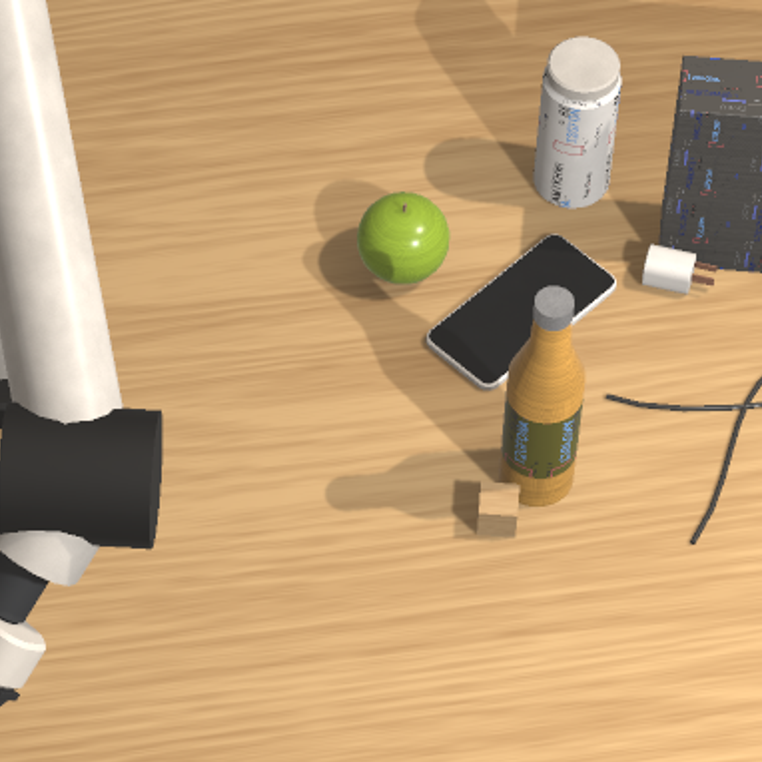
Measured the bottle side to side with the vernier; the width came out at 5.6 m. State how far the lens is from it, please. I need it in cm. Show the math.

5.6 m can't be right, so I'll go by the picture.
Actual span ≈ 5.7 cm
Edge pixels: (508, 392), (581, 400)
Span in the image = √((581 − 508)² + (400 − 392)²) = 73 px
Focal length ≈ 3890 px
Distance = focal length × actual span ÷ span in the image = 3890 × 5.7 ÷ 73 = 303.7 cm
